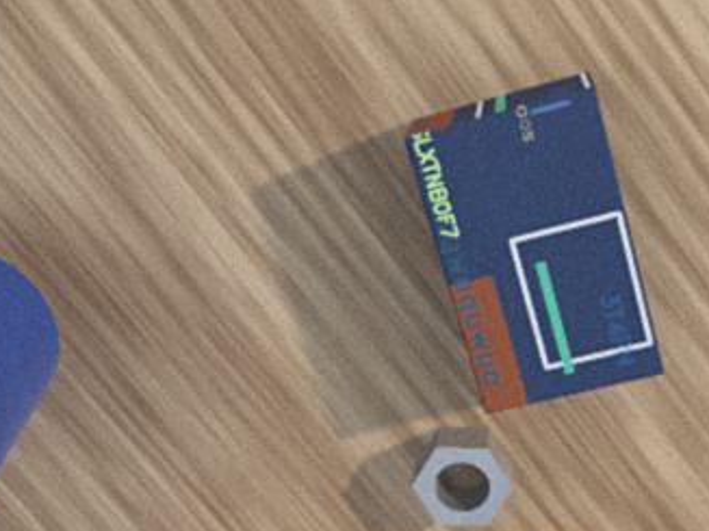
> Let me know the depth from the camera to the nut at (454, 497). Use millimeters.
319 millimeters
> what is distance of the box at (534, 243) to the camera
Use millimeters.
270 millimeters
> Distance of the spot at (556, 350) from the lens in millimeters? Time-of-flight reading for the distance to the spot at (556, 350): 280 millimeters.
280 millimeters
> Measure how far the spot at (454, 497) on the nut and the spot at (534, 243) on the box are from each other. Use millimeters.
93 millimeters
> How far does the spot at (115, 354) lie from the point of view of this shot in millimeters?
330 millimeters
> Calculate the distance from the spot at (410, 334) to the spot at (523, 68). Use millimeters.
85 millimeters
